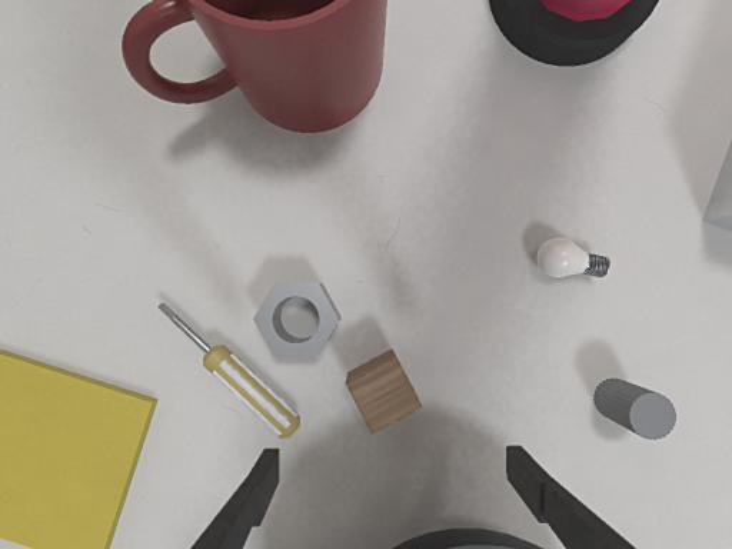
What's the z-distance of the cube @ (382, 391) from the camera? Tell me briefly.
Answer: About 19.6 cm from the camera.
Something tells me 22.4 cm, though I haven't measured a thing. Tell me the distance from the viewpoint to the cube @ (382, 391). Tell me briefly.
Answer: 19.6 cm.
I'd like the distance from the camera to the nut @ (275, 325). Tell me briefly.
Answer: I'd estimate 20.9 cm.
